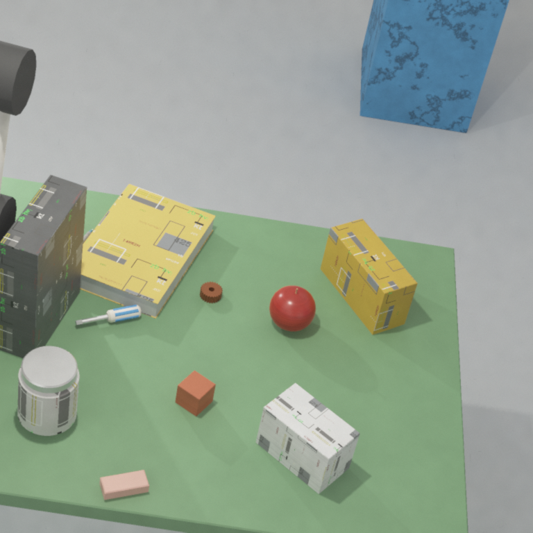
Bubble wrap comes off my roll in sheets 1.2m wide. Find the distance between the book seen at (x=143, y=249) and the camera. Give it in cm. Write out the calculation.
Actual size: about 16.7 cm
Edges: (92, 231), (188, 268)
Apparent size = sqrt((188 - 92)^2 + (268 - 231)^2) = 103 px
Focal length: about 1310 px
Distance = focal length * actual size / apparent size = 1310 * 16.7 / 103 = 212.4 cm
